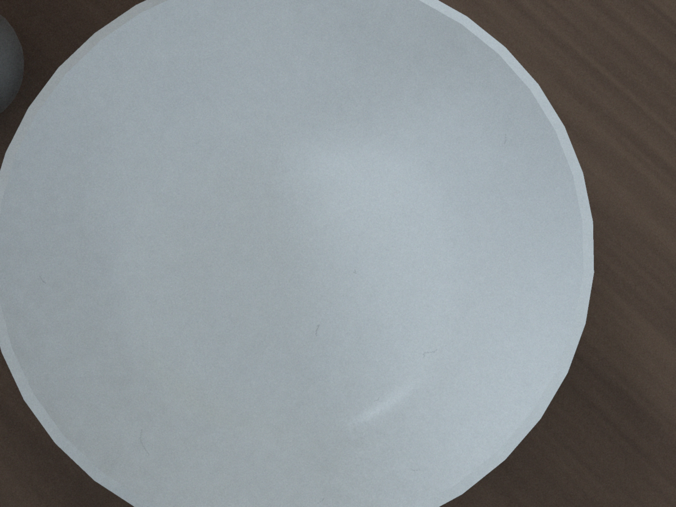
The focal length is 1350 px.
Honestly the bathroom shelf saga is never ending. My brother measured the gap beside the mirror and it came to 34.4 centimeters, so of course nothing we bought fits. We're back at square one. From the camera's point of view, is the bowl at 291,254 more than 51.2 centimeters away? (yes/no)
no
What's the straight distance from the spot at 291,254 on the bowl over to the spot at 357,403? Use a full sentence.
As the crow flies, the spot at 291,254 on the bowl to the spot at 357,403 is 5.1 centimeters.
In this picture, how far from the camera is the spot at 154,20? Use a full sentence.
Relative to the camera, the spot at 154,20 sits at a depth of 40.4 centimeters.
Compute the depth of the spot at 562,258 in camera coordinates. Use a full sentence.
The range from the camera to the spot at 562,258 is 38.8 centimeters.
